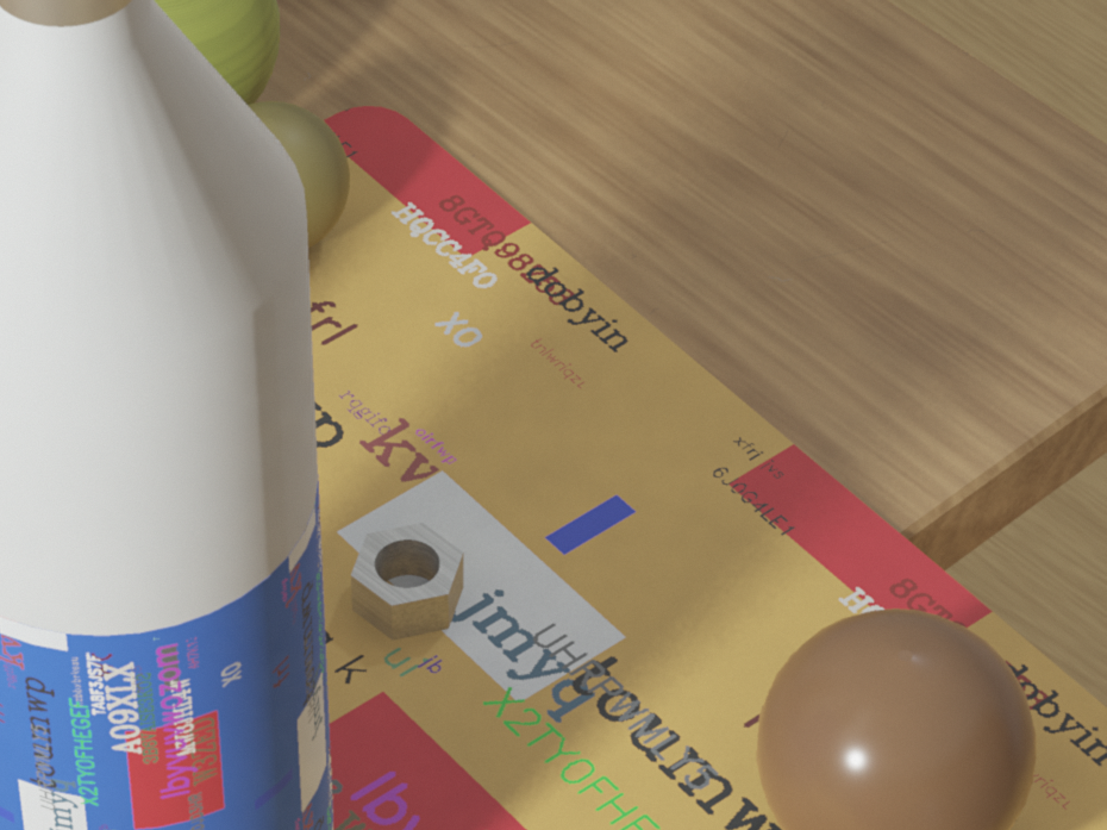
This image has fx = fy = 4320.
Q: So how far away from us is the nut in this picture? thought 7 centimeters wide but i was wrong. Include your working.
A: True size ≈ 2.8 cm
Opposite edges: (351, 581), (462, 581)
Size in the image = 462 - 351 = 111 px
Depth = focal length · true size / size in the image = 4320 · 2.8 / 111 = 109.0 cm
